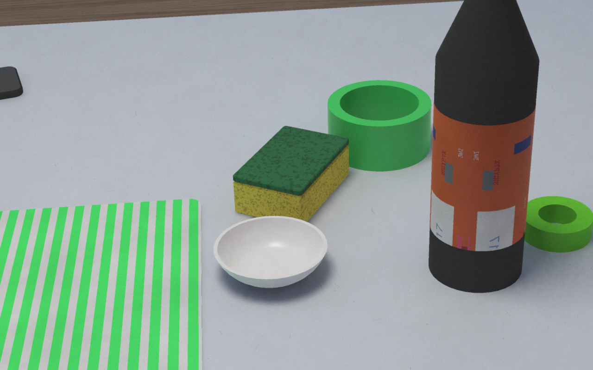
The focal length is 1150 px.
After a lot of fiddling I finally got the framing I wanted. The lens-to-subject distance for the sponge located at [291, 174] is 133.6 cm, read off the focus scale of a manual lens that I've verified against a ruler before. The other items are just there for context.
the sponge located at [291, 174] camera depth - 133.6 cm
